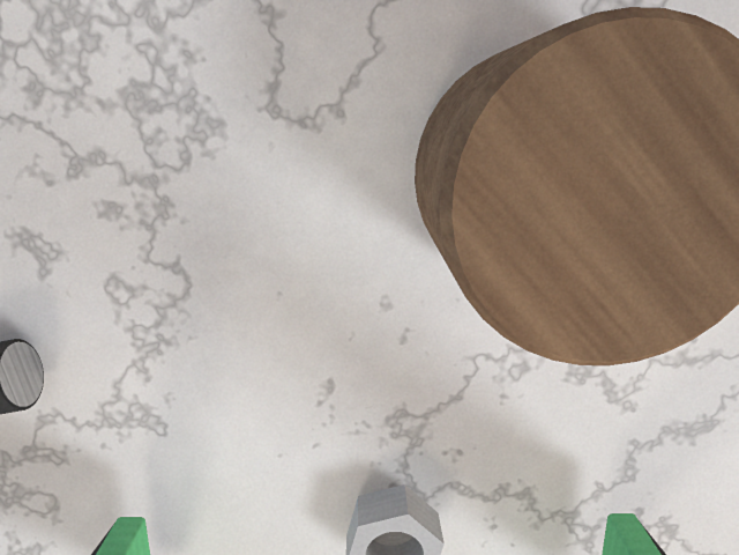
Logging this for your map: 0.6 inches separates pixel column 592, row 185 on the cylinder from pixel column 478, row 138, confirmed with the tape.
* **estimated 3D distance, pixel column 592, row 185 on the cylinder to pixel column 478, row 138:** 0.6 inches
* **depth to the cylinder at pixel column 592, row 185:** 2.7 inches
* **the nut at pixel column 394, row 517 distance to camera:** 4.5 inches
